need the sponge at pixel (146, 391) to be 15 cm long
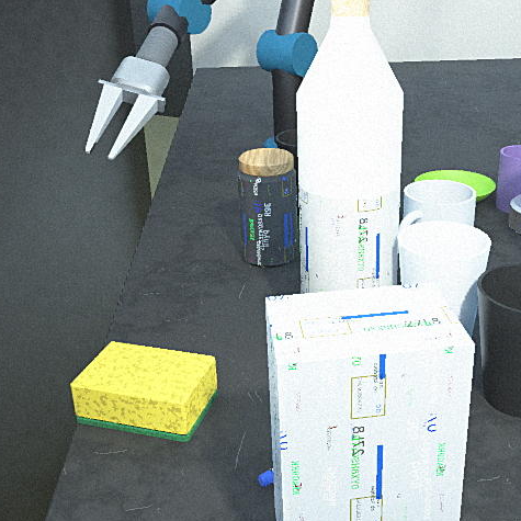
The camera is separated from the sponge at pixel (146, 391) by 53 cm.
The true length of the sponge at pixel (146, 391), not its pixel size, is 11 cm.
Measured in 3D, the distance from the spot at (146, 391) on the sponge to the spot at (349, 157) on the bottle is 24 cm.
